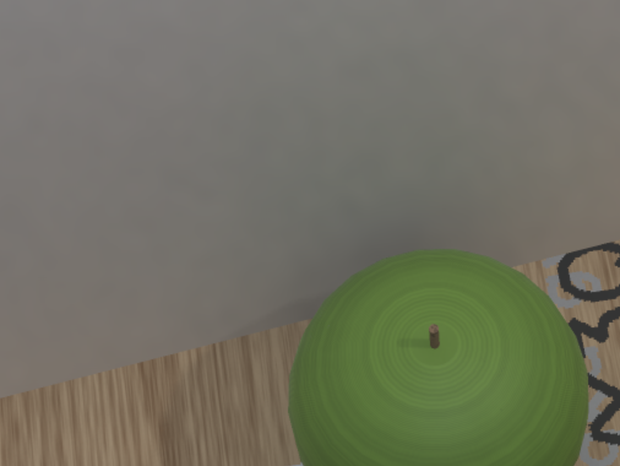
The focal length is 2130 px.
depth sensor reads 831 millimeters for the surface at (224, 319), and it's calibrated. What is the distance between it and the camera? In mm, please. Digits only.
831
